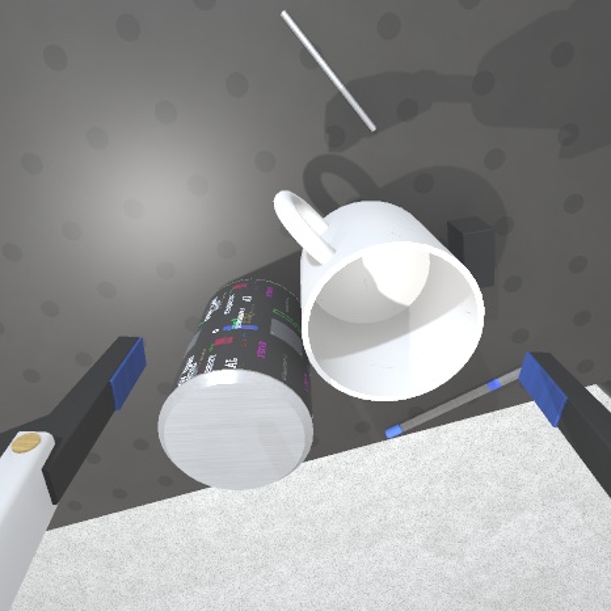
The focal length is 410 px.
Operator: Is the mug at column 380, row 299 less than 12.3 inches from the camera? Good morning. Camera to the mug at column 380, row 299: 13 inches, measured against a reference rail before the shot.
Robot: No
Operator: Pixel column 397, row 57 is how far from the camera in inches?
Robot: 10.1 inches
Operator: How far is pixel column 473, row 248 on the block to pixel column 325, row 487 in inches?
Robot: 74.9 inches
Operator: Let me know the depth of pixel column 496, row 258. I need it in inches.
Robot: 12.7 inches
